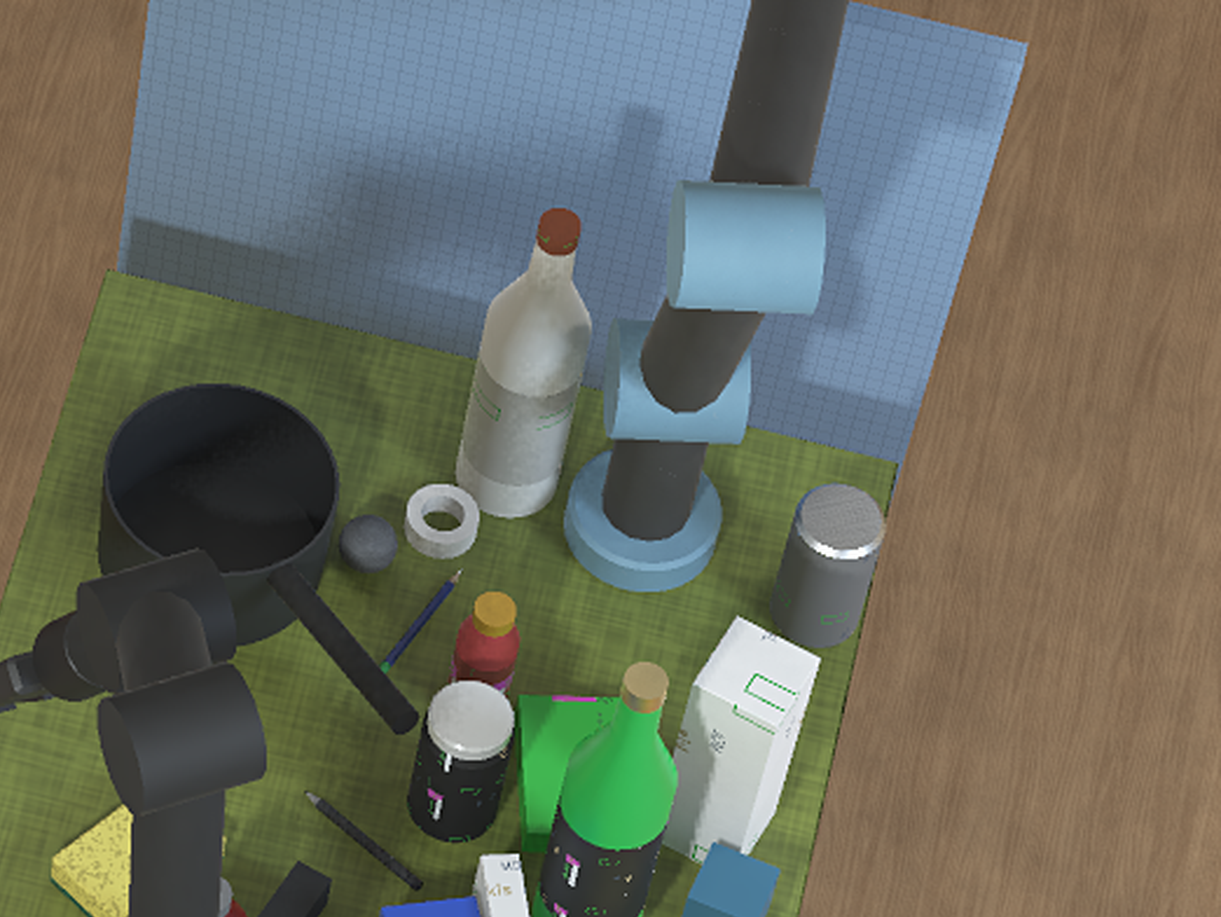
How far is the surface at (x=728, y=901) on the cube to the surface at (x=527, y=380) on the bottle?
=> About 1.3 feet.
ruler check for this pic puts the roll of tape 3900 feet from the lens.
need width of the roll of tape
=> About 0.2 feet.
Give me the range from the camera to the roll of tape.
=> 3900 feet can't be right. It looks like about 15.3 feet.
